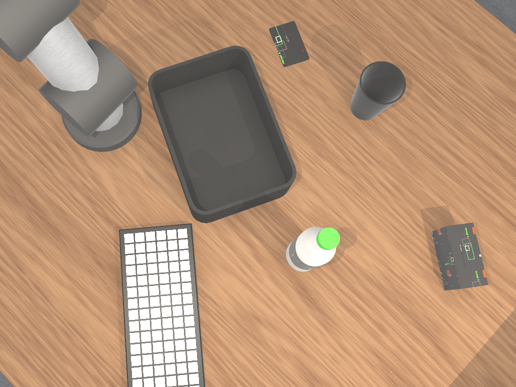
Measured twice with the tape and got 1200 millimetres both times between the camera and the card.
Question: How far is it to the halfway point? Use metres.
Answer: 0.6 m

